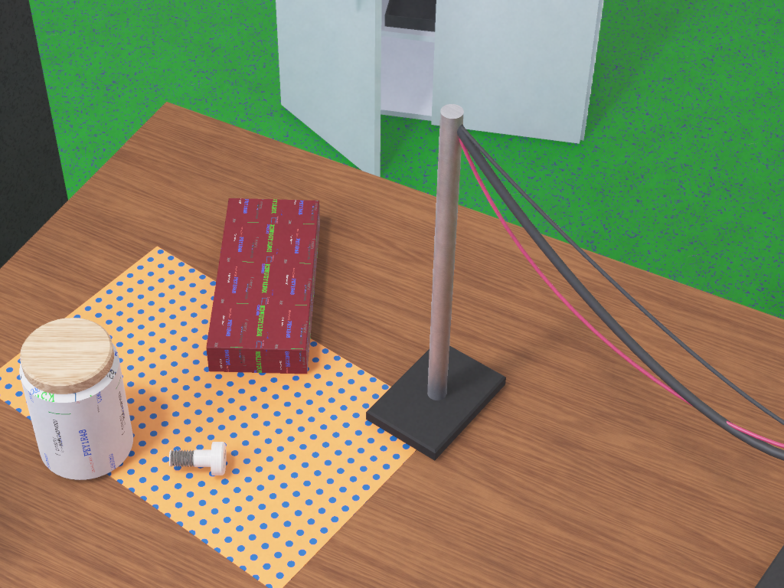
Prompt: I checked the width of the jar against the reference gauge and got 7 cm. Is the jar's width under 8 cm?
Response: Yes

